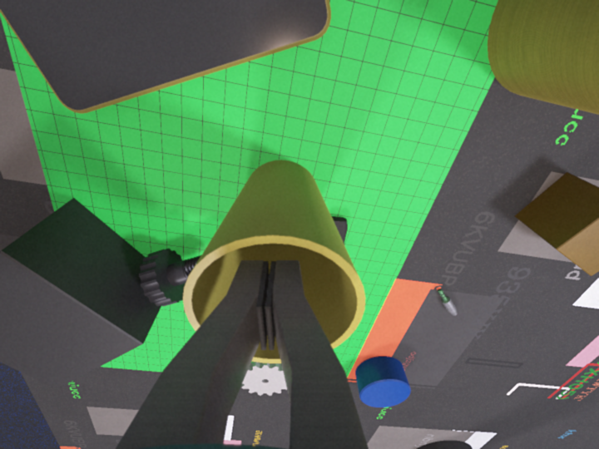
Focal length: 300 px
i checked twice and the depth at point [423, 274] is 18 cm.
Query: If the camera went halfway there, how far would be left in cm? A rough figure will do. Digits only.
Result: 9
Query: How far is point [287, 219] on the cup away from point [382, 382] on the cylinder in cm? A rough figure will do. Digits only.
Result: 18
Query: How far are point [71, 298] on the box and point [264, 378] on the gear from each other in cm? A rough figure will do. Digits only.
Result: 15
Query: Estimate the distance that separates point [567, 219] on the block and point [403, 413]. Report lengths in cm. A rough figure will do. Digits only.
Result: 22
